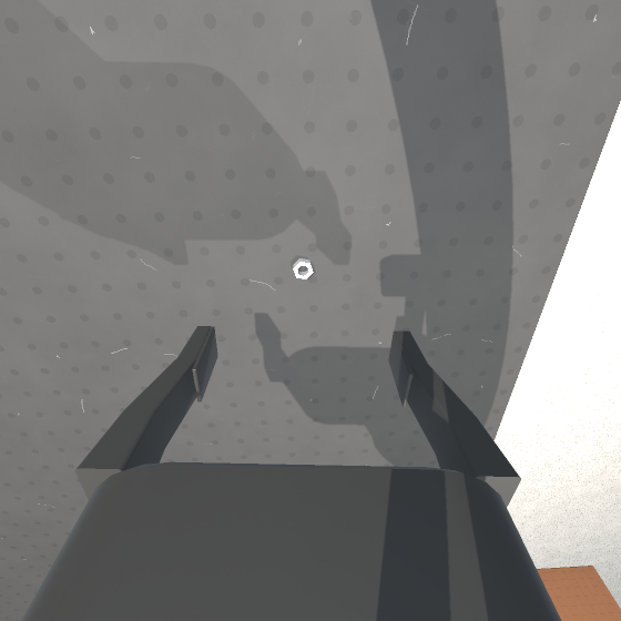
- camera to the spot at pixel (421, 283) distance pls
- 275 mm.
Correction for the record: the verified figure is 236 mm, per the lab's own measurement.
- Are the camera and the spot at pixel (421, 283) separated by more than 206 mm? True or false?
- True.
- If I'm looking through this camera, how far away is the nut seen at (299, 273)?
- 225 mm.
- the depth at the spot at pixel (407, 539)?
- 73 mm.
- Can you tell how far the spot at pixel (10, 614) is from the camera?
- 471 mm.
